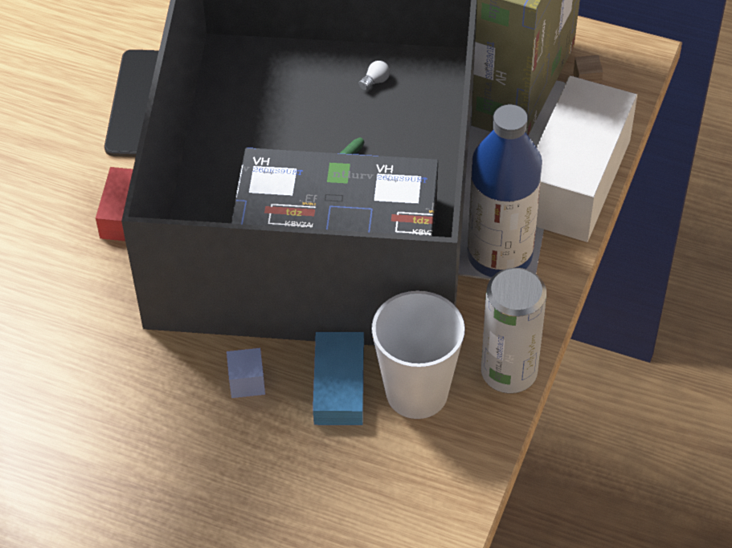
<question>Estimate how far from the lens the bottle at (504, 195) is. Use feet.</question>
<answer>5.5 feet</answer>
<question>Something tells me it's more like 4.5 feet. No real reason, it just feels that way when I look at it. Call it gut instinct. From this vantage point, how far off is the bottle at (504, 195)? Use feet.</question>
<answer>5.5 feet</answer>
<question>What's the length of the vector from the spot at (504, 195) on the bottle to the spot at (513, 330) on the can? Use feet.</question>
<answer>0.4 feet</answer>
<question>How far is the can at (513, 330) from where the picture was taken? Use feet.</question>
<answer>5.3 feet</answer>
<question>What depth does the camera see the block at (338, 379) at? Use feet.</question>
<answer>5.5 feet</answer>
